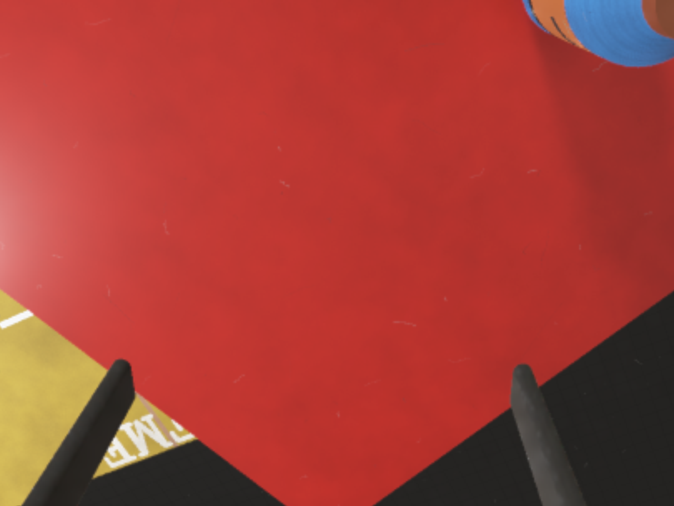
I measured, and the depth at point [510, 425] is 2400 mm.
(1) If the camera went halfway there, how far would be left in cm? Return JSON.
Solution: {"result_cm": 120}
